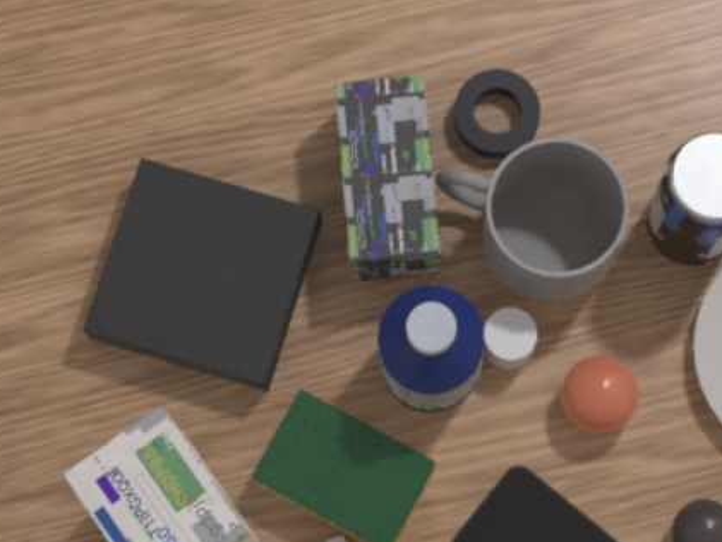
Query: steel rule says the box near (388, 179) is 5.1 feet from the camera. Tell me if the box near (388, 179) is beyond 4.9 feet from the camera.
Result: yes
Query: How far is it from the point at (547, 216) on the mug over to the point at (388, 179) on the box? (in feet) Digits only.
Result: 0.4
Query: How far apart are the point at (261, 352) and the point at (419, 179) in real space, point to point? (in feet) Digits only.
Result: 0.5
